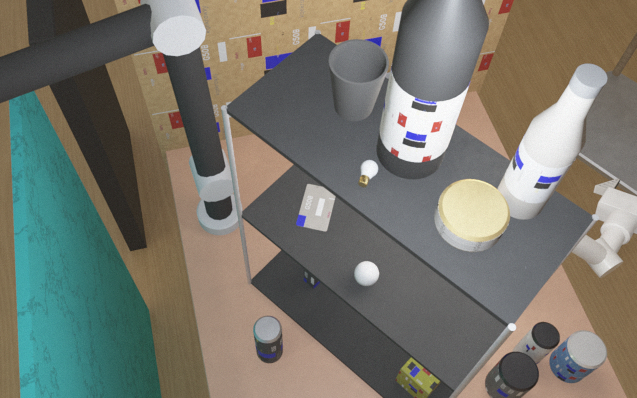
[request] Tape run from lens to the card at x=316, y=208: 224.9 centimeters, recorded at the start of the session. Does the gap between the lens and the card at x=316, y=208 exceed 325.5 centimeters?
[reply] no
